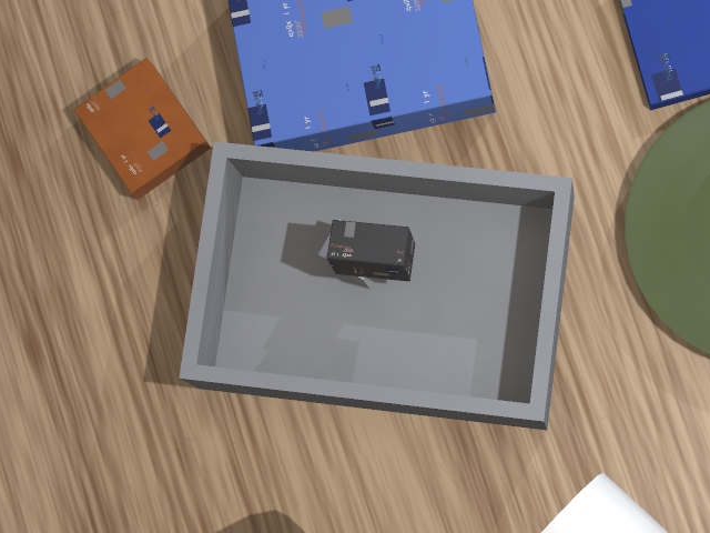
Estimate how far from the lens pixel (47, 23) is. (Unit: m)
1.77 m
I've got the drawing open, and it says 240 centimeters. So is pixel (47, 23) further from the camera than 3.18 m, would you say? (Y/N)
N
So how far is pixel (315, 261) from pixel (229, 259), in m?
0.1 m
